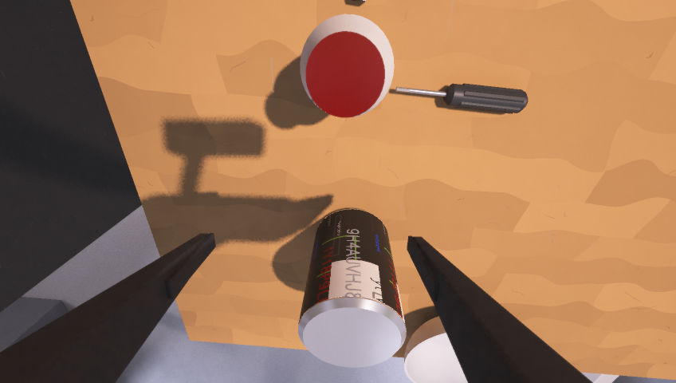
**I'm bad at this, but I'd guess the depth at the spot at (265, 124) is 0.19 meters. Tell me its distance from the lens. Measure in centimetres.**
22.2cm

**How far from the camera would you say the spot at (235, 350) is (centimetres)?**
146.1cm

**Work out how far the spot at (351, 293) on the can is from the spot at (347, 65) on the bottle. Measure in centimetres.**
13cm

